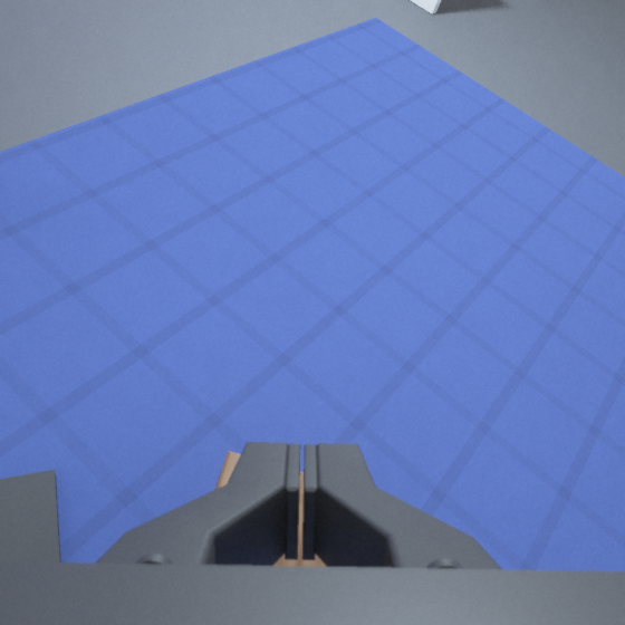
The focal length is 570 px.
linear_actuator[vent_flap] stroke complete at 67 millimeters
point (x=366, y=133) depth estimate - 330 millimeters
